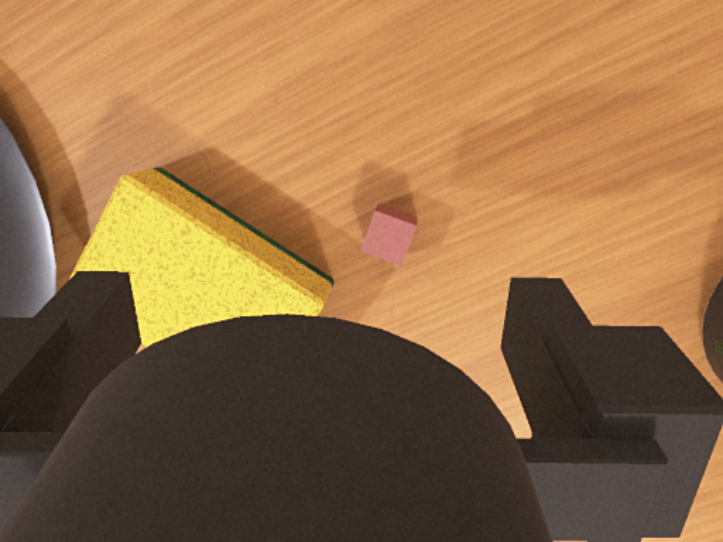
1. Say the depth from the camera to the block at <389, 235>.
Somewhere near 25 cm.
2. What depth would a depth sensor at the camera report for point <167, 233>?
Approximately 24.4 cm.
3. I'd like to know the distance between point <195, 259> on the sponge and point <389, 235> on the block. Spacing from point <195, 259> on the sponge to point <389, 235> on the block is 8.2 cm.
8.2 cm
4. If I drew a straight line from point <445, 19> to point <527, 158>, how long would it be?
I get 6.8 cm.
